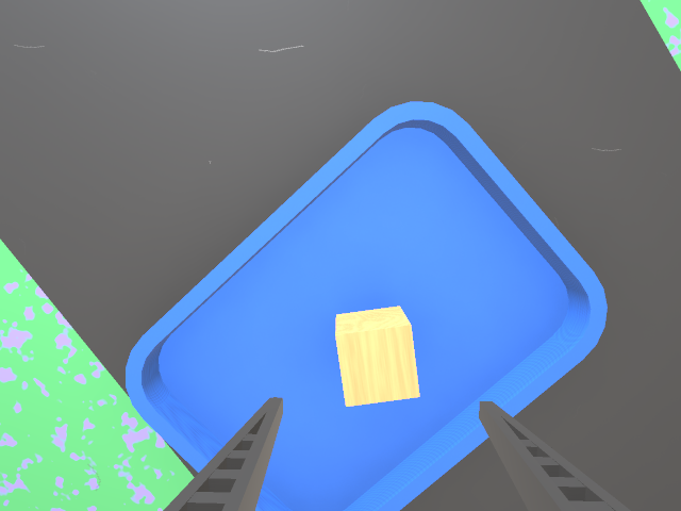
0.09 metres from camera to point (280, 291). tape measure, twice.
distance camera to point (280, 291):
0.09 metres
